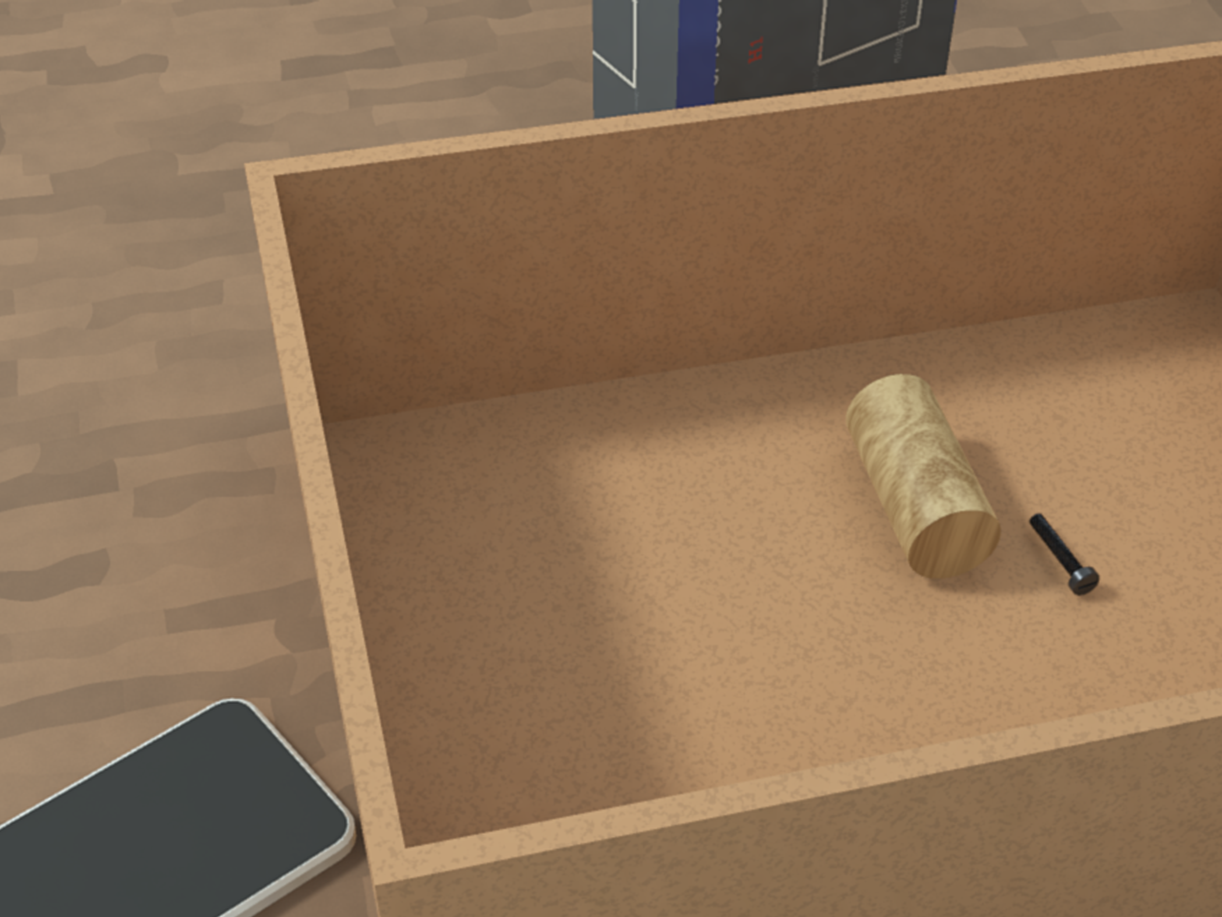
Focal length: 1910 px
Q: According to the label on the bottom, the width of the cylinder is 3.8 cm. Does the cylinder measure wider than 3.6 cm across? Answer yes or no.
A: Yes
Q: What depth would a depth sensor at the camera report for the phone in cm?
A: Roughly 65.5 cm
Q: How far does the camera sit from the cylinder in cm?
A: Roughly 76.1 cm
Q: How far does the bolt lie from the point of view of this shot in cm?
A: Roughly 77.5 cm
